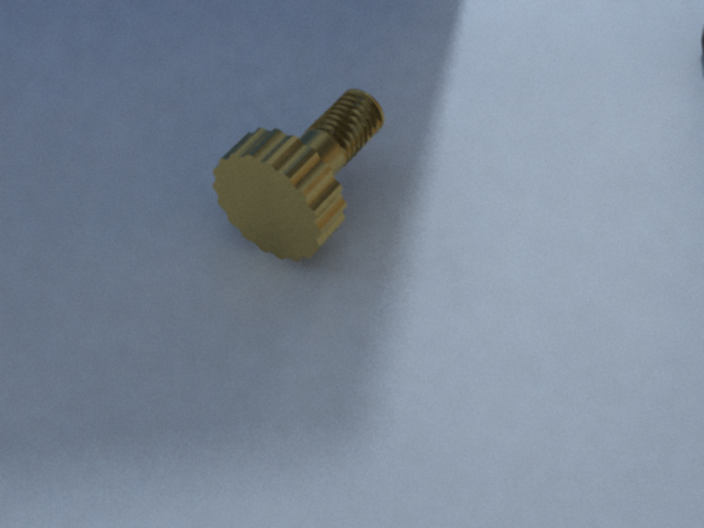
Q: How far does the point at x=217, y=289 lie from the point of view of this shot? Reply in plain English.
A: Depth: 18.5 inches.
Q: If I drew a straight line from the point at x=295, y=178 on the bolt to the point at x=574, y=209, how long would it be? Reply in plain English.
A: Close to 3.6 inches.
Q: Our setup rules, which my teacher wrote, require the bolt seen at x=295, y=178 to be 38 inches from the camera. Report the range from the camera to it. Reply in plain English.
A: It's 17.8 inches away.
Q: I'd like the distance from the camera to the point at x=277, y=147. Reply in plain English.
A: The camera is 18 inches from the point at x=277, y=147.
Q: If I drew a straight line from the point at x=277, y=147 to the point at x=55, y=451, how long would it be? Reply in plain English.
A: Around 4.1 inches.
